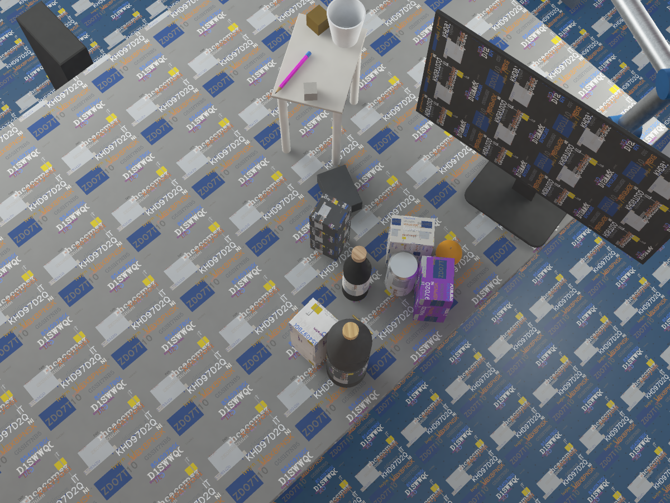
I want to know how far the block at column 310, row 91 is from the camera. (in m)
1.77 m
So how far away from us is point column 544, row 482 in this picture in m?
2.69 m
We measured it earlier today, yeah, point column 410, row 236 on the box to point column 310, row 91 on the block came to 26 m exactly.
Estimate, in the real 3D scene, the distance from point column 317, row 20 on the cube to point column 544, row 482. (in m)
1.64 m
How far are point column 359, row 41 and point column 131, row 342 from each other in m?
0.82 m
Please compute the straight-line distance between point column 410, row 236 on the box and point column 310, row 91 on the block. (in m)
About 0.37 m, going by the photo. Is 26 m a typo?
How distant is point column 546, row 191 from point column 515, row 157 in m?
0.11 m
